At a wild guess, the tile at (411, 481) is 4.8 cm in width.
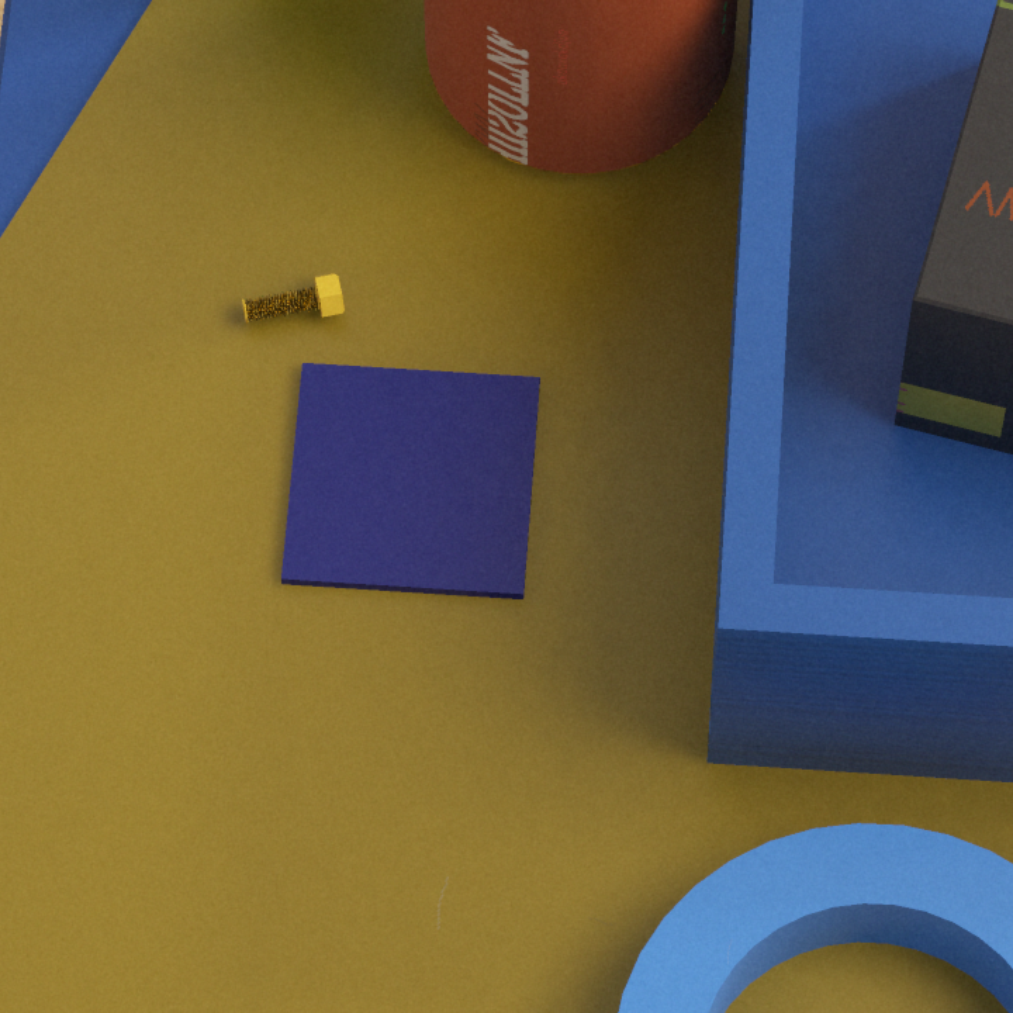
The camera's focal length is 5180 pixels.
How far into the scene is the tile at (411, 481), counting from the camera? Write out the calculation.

True span ≈ 5.5 cm
Endpoints: (292, 473), (531, 488)
Apparent span = √((531 − 292)² + (488 − 473)²) = 239 px
Distance from the camera = focal length × true span / apparent span = 5180 × 5.5 / 239 = 119.2 cm
